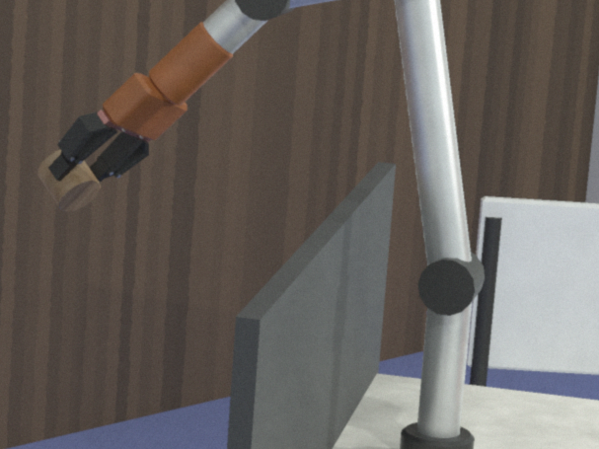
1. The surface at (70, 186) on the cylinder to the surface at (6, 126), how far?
2.47 m
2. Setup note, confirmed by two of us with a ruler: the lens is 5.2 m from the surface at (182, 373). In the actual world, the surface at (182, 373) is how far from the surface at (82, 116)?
3.05 m
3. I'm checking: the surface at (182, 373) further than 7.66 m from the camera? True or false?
False
